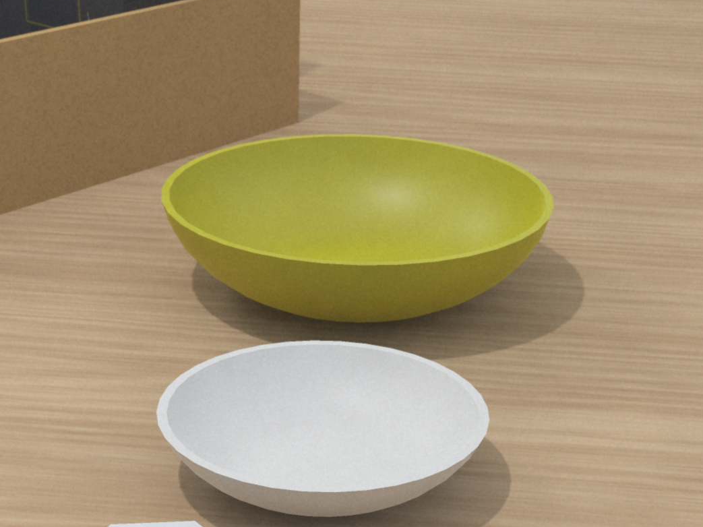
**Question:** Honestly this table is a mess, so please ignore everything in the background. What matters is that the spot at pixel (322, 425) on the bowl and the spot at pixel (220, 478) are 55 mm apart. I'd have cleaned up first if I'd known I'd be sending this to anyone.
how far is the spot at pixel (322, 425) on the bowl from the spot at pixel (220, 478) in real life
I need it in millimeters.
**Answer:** 55

